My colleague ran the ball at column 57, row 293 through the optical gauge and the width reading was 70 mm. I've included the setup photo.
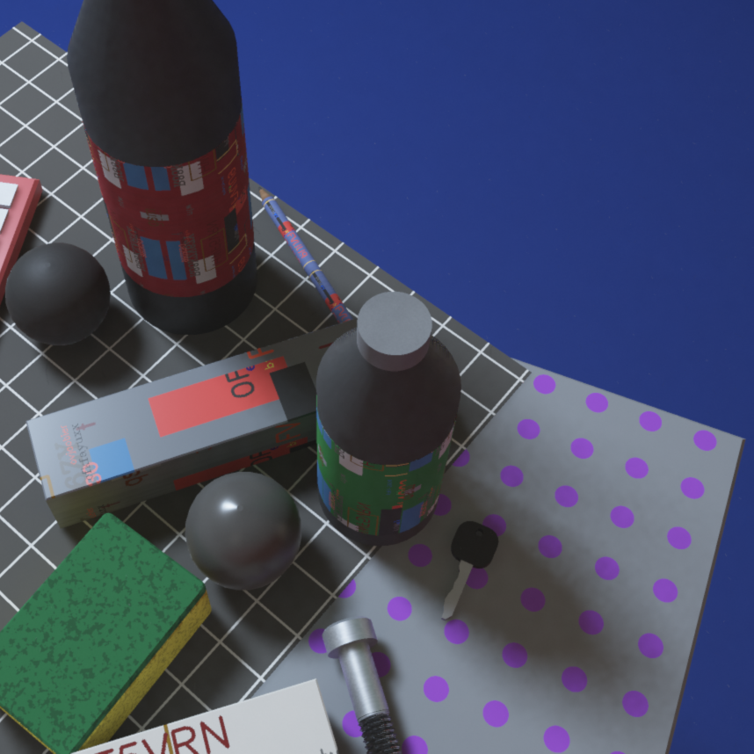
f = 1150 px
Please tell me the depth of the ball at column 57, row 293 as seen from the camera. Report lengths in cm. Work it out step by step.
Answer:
True size = 7.0 cm (your figure)
Opposite edges: (5, 293), (110, 293)
Apparent size = 110 - 5 = 105 px
Depth = focal length * true size / apparent size = 1150 * 7.0 / 105 = 76.7 cm
